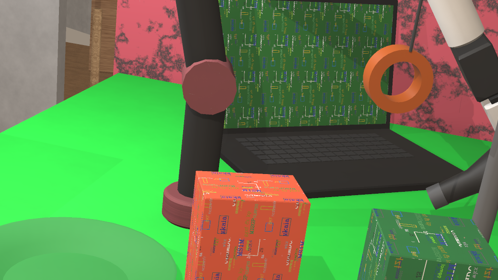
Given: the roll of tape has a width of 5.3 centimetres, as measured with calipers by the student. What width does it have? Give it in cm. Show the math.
Real span ≈ 5.3 cm (from the question)
So the width is 5.3 cm.
